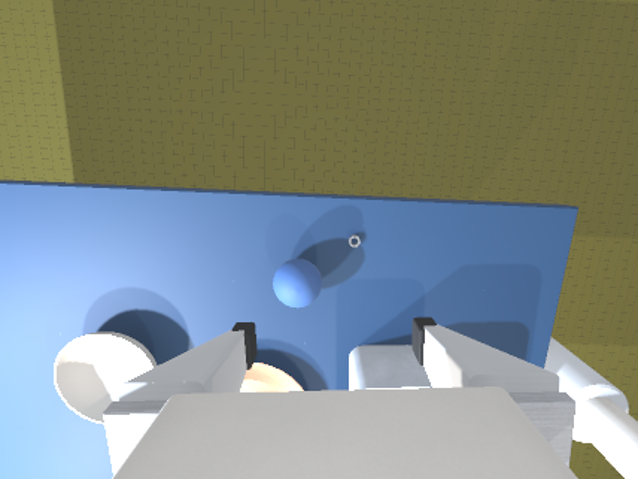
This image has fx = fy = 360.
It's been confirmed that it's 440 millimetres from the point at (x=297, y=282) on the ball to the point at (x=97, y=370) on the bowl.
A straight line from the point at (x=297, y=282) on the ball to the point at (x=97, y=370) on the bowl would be 440 millimetres long.
